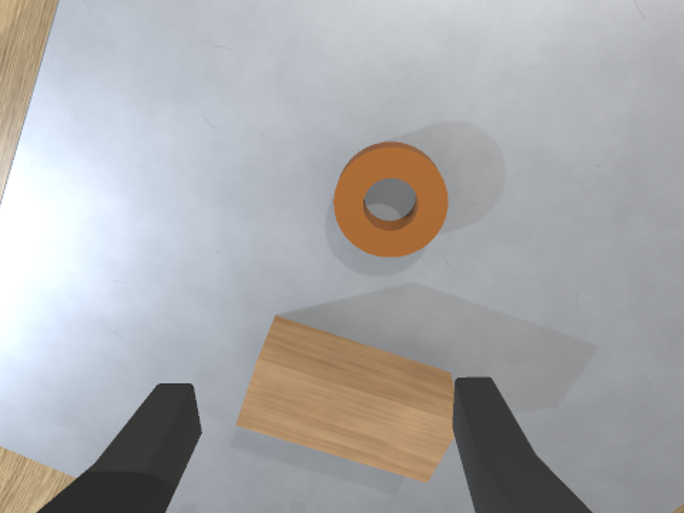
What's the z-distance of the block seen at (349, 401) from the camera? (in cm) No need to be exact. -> 28 centimeters
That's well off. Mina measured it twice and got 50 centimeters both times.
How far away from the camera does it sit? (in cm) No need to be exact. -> 50 centimeters
